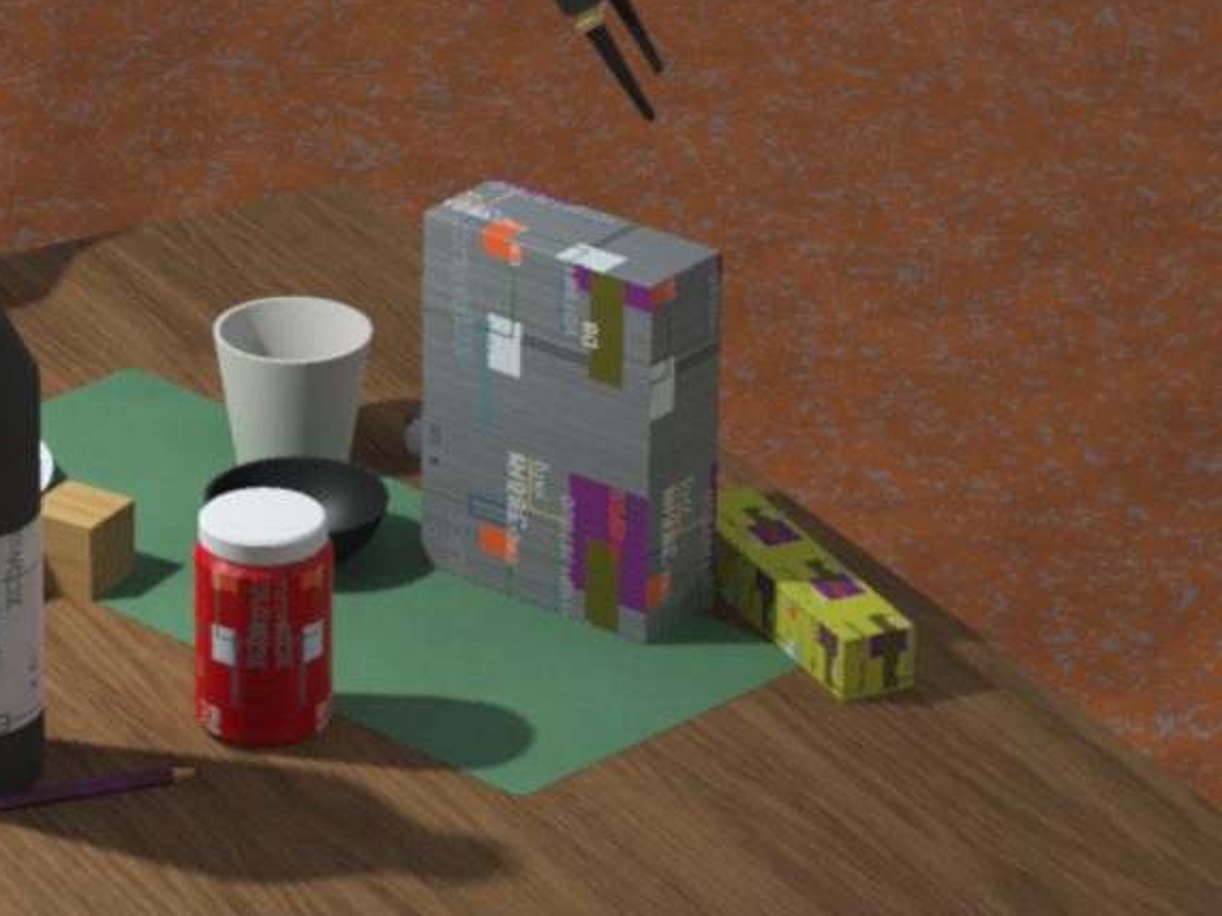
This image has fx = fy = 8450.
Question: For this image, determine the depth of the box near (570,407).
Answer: 4.61 m

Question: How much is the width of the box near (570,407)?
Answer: 0.17 m

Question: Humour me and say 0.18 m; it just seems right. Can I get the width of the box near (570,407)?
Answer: 0.17 m

